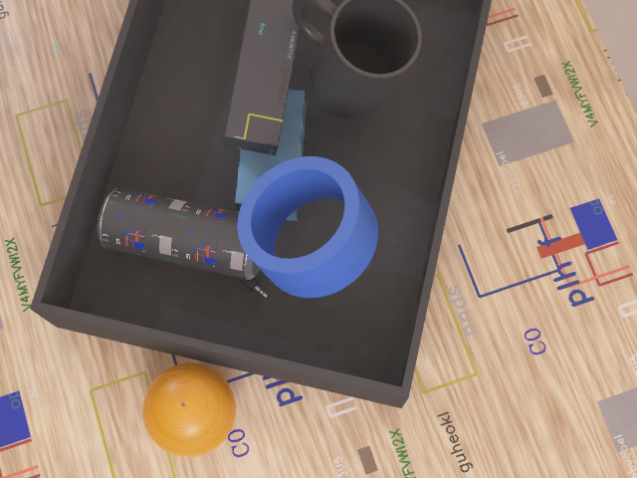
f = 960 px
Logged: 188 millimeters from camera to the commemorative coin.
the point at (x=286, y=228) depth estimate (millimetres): 837
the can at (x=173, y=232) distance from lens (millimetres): 776
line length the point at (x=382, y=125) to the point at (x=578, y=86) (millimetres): 184
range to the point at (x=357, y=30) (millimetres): 798
